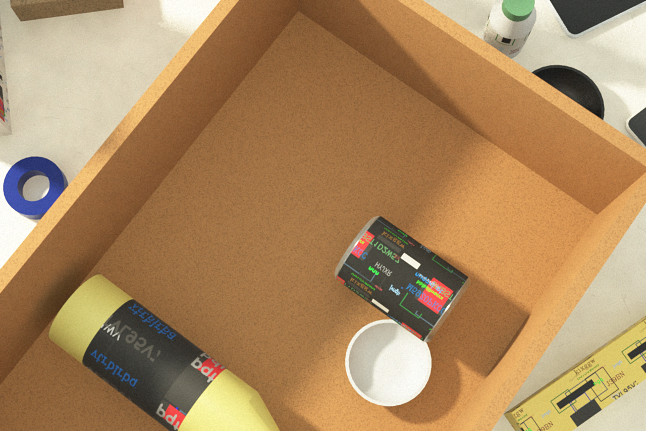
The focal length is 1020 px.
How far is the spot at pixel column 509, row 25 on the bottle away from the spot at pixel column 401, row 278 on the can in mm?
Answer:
276 mm
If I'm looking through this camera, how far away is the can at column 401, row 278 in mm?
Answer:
928 mm
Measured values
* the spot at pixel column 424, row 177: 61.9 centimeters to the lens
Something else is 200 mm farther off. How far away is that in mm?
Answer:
819 mm
